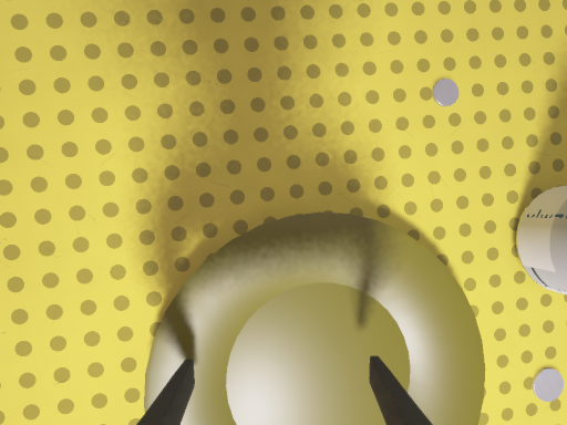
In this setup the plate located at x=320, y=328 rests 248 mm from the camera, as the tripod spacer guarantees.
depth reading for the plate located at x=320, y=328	248 mm
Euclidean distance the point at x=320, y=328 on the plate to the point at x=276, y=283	54 mm
